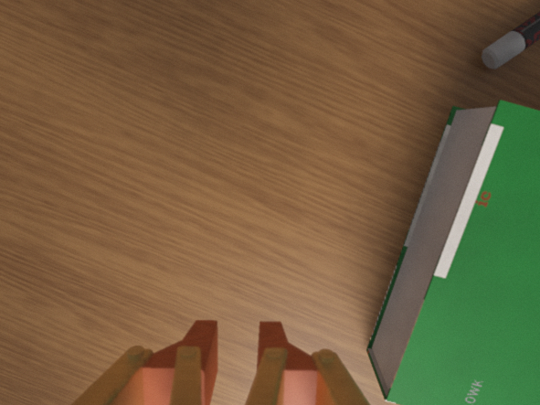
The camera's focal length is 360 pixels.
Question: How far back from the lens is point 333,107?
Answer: Roughly 160 mm.

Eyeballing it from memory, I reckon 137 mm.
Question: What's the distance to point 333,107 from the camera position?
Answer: Roughly 160 mm.

